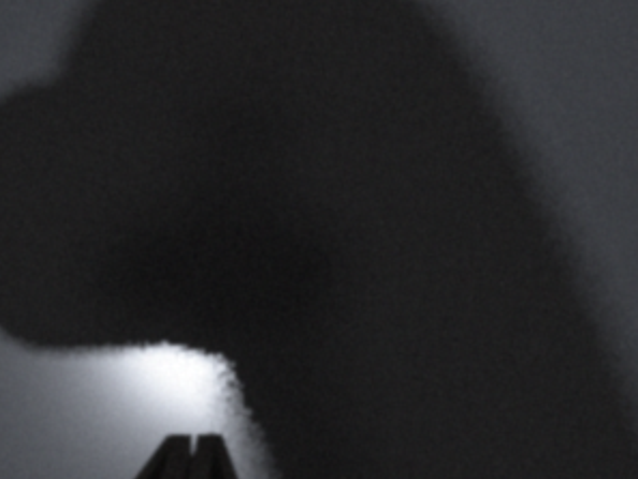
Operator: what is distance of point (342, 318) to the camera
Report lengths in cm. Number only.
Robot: 16.2
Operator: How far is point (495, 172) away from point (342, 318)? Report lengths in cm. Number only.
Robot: 3.9
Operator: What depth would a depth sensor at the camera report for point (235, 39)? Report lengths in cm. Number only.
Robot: 15.4
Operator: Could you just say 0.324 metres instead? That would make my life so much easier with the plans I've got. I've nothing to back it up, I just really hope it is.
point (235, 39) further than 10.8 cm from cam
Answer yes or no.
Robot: Yes.
